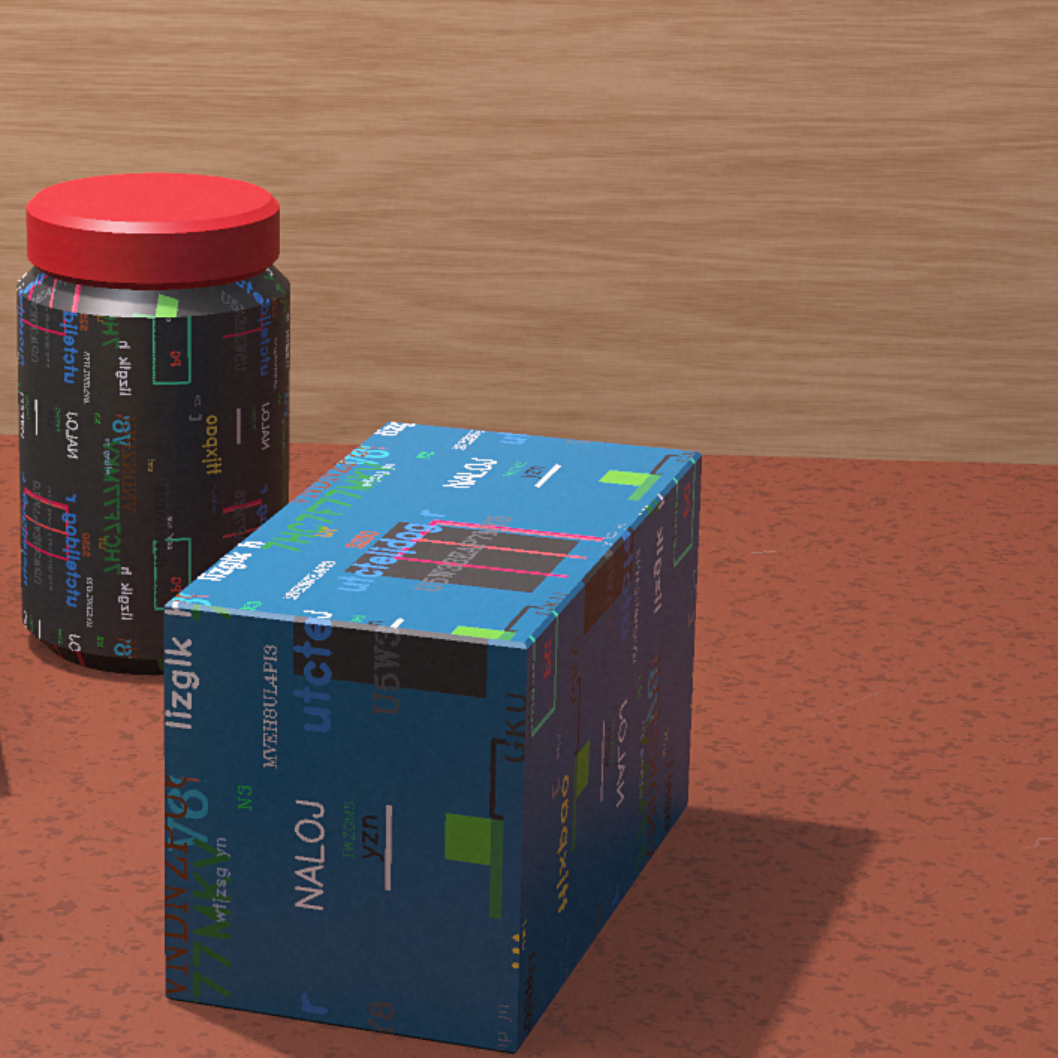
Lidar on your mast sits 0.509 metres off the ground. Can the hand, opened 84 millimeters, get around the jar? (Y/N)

Y.

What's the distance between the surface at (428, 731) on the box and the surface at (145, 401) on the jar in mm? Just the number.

194

